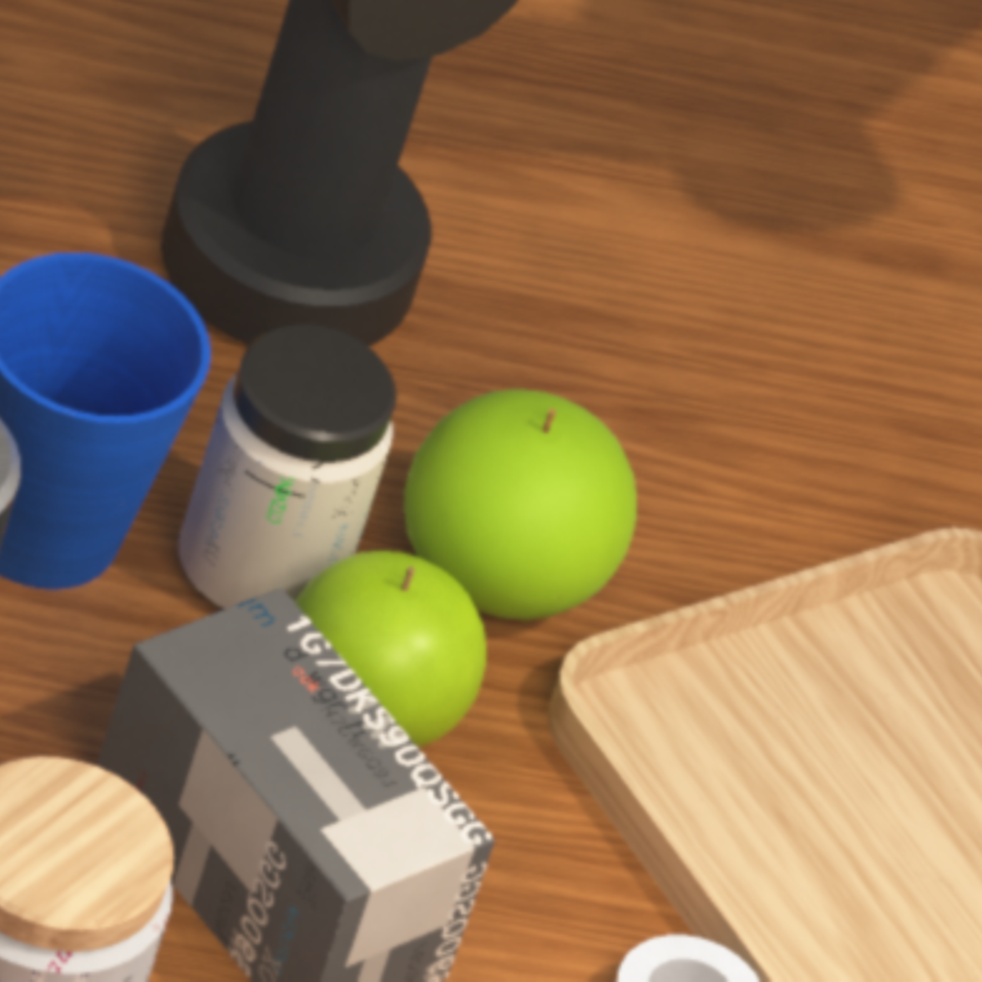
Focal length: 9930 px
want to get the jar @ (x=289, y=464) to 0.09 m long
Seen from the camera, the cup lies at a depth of 3.5 m.
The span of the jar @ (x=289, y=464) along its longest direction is 0.1 m.
